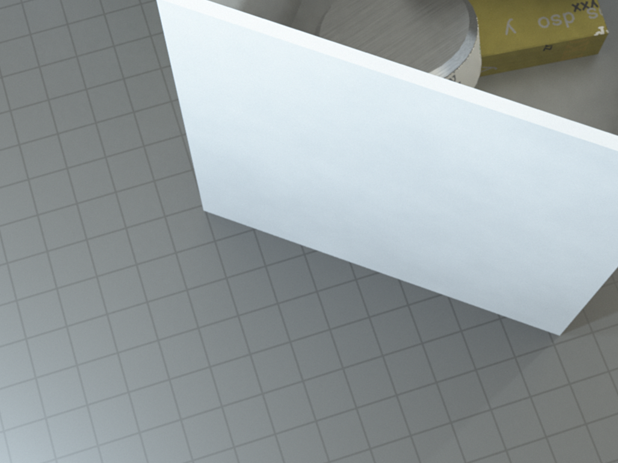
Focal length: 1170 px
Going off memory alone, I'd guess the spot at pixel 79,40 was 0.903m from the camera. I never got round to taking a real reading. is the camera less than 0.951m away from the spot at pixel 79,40 yes
